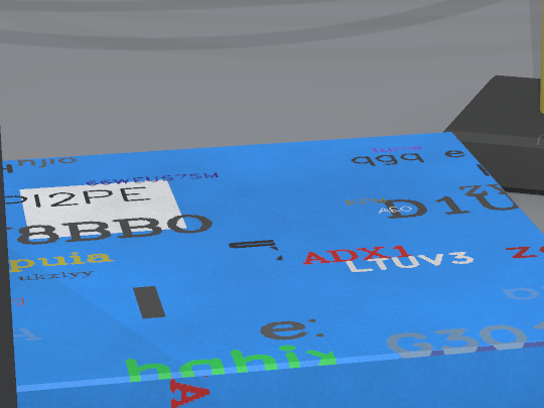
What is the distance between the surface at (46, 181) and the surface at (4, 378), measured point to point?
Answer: 7.1 inches
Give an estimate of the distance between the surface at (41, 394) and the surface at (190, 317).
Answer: 1.5 inches
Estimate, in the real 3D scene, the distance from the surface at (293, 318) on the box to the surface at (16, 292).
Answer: 2.2 inches
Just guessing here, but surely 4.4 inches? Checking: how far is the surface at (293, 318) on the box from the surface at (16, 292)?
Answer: 2.2 inches
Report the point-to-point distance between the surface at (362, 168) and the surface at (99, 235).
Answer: 2.8 inches
